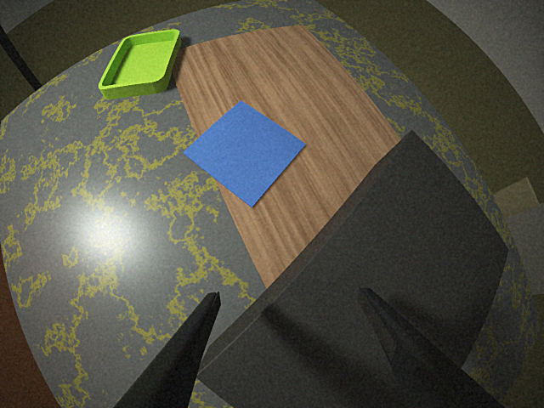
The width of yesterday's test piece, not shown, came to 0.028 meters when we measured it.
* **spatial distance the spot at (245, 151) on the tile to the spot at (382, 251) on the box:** 0.15 meters
